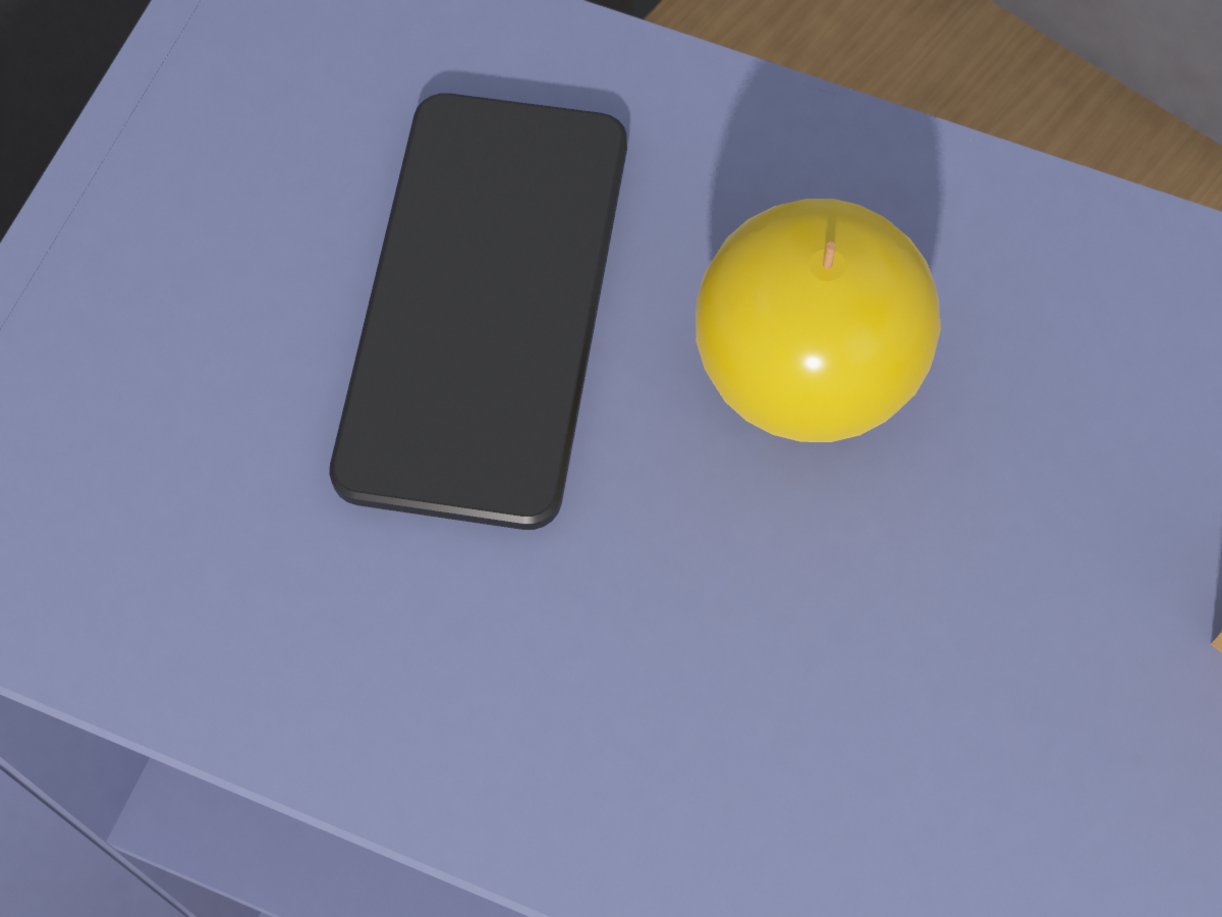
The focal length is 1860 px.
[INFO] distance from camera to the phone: 55.9 cm
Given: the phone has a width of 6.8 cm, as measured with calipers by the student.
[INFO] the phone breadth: 6.8 cm
